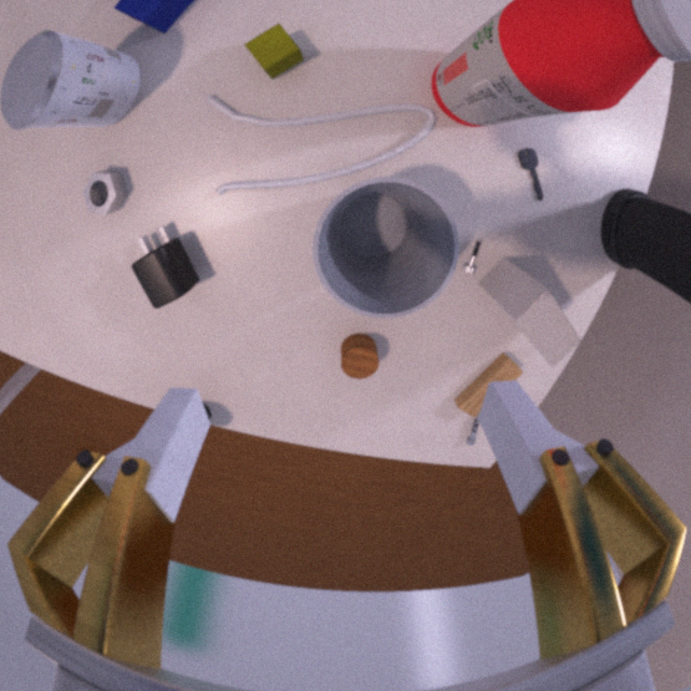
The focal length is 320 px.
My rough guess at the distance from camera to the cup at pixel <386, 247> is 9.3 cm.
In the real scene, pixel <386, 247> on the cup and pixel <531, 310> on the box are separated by 12.9 cm, point to point.
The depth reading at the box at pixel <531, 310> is 20.8 cm.
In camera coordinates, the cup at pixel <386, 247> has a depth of 26 cm.
